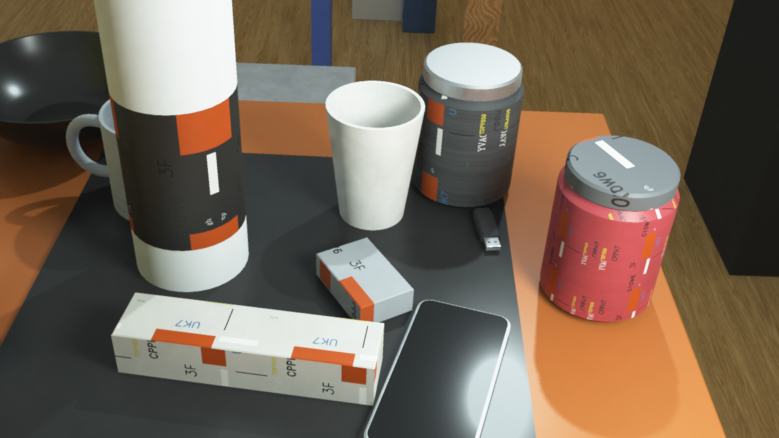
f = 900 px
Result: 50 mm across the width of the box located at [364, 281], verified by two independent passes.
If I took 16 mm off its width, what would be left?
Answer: 34 mm
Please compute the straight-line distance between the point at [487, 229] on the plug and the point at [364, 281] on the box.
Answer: Around 136 mm
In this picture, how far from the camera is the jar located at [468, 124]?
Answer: Around 737 mm
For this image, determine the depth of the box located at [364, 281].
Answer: Around 675 mm
